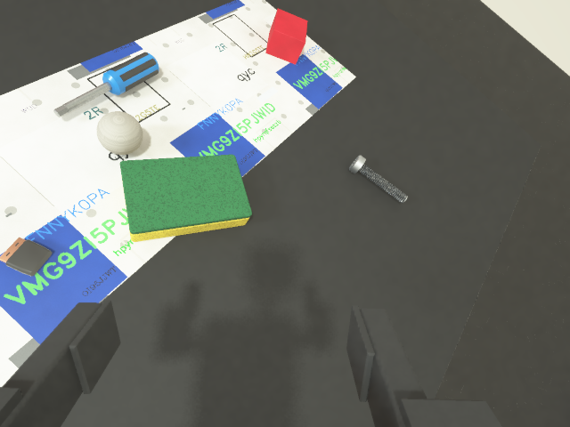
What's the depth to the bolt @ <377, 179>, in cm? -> 40 centimetres.
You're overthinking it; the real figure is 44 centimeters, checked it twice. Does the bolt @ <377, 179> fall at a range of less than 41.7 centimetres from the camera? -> Nope.
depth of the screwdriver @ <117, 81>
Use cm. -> 34.6 centimetres.
